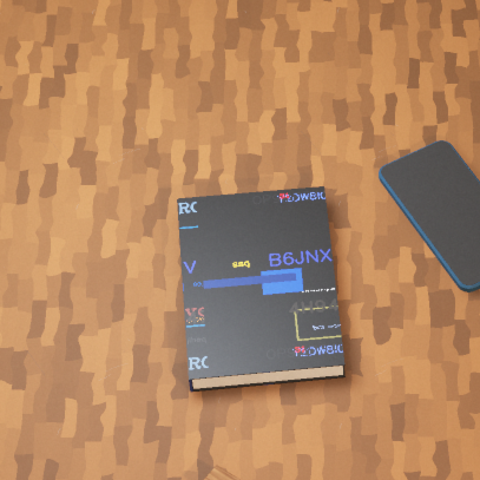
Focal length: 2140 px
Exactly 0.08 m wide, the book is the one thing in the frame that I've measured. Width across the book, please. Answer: 0.08 m
